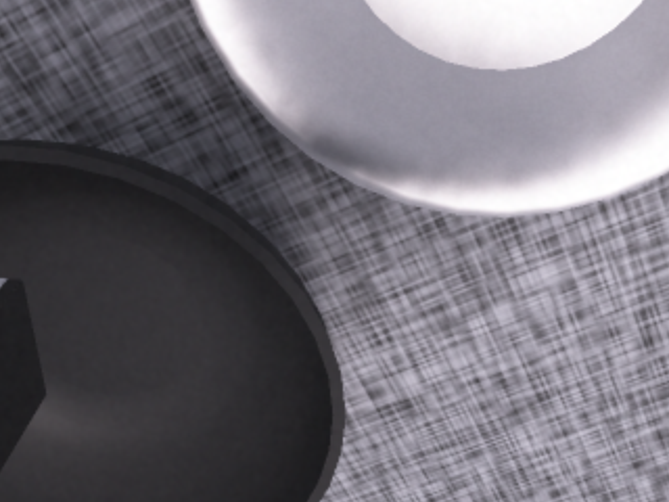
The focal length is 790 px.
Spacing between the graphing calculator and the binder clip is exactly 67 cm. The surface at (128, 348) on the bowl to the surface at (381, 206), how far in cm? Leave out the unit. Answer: 8.1
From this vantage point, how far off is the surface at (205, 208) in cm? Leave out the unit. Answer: 15.8
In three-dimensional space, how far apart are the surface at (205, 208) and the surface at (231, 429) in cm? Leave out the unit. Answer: 8.9
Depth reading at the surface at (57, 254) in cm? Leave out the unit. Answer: 20.9
